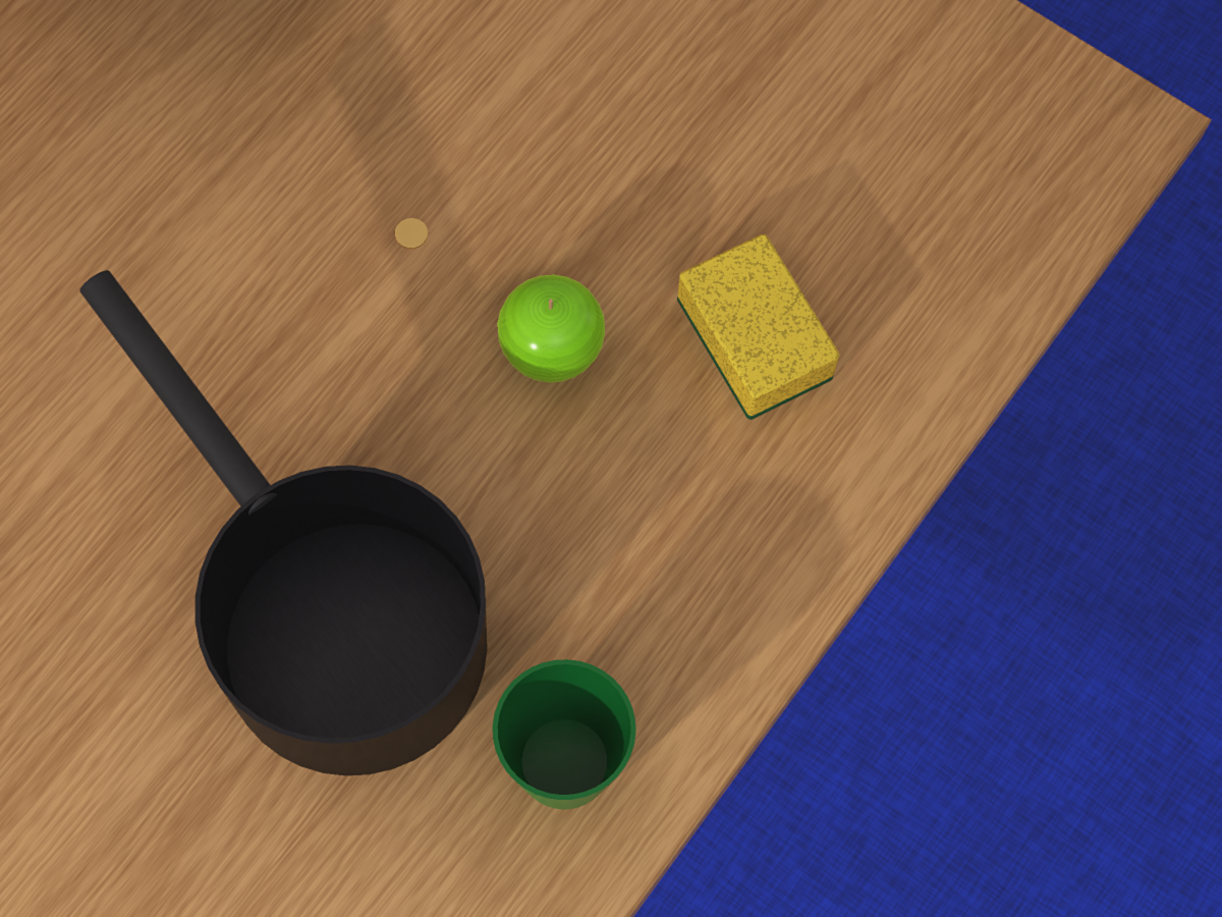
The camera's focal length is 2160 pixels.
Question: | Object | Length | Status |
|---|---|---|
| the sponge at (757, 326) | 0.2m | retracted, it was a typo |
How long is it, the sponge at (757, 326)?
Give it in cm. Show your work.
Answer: Distance from the camera ≈ 140.2 cm
Edge pixels: (716, 256), (799, 395)
Size in pixels = √((799 − 716)² + (395 − 256)²) = 162 px
Real size = distance from the camera × size in pixels ÷ focal length = 140.2 × 162 ÷ 2160 = 10.5 cm
